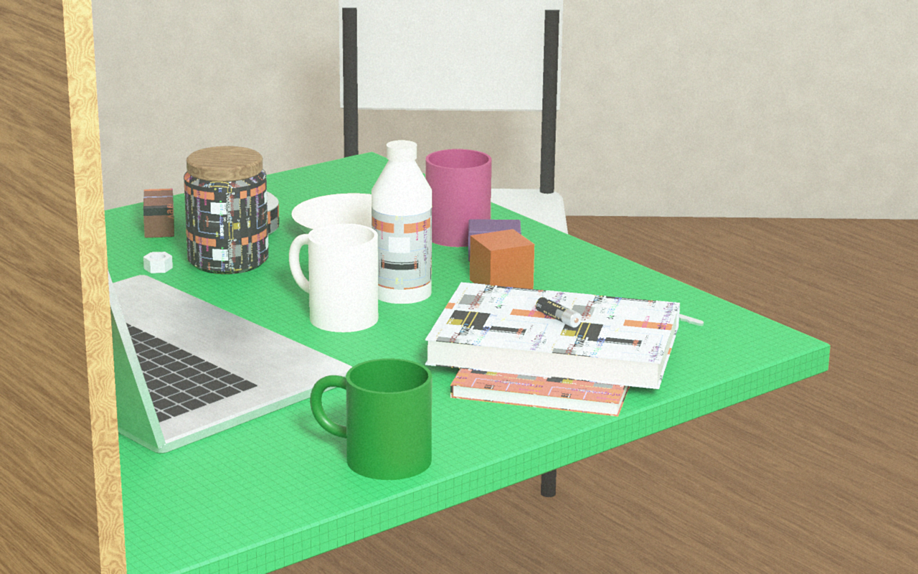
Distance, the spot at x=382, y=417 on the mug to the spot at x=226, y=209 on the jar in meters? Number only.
0.5
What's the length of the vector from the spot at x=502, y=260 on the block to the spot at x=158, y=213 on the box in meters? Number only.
0.4
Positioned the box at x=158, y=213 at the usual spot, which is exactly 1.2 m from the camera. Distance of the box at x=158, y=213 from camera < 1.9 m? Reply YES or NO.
YES
